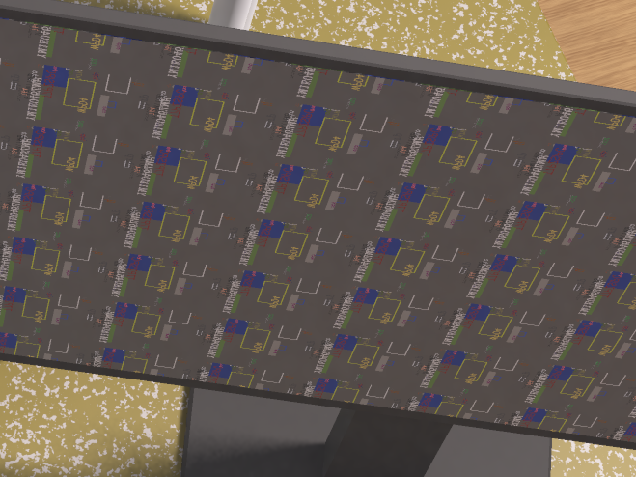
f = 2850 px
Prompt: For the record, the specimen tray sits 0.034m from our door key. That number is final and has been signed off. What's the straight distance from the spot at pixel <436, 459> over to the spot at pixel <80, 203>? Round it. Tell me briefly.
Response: Roughly 0.4m.

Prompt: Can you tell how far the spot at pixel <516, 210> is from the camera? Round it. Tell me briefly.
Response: 1.3m from the camera.

